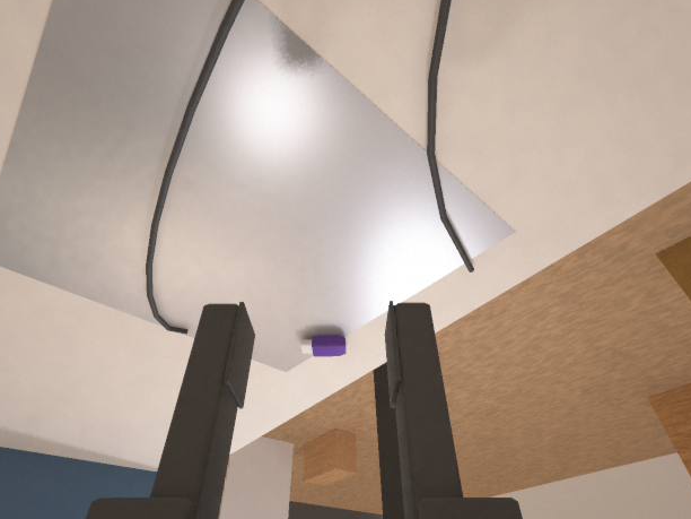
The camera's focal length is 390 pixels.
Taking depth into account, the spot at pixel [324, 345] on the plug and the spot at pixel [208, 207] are 6.3 in apart.
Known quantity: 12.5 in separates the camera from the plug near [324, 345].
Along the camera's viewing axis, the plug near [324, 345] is 12.5 in out.
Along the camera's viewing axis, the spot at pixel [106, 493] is 21.9 in out.
